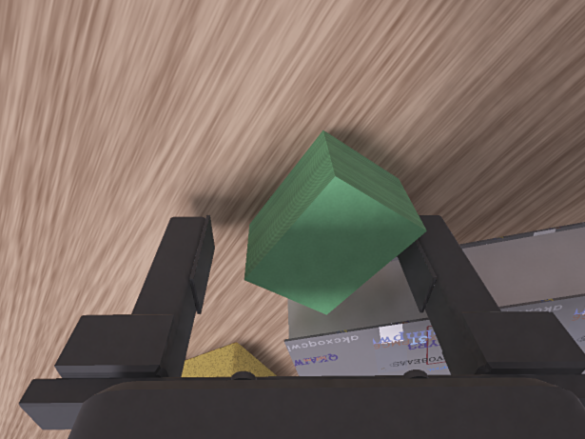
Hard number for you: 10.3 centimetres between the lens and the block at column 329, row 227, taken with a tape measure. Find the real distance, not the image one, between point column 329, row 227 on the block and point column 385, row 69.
Straight line: 5.1 centimetres.

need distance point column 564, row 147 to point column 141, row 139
Straight line: 14.7 centimetres.

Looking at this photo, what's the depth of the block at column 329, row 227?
The depth is 10.3 centimetres.

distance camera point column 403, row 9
9.3 centimetres.

